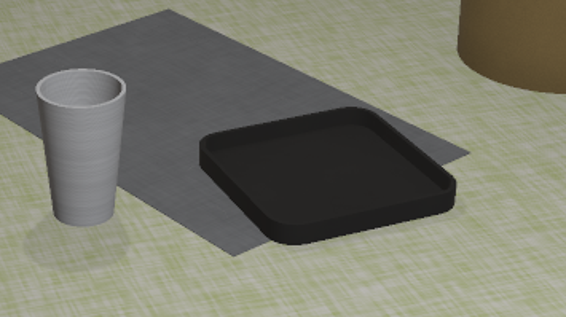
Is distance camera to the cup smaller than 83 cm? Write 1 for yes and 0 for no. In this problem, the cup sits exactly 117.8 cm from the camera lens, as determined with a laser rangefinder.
0
